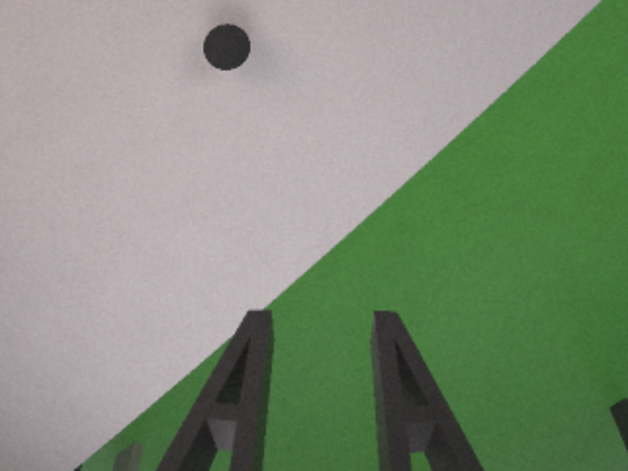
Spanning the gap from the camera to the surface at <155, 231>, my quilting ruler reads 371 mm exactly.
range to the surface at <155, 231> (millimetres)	371
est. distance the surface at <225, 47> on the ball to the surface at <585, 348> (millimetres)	1866
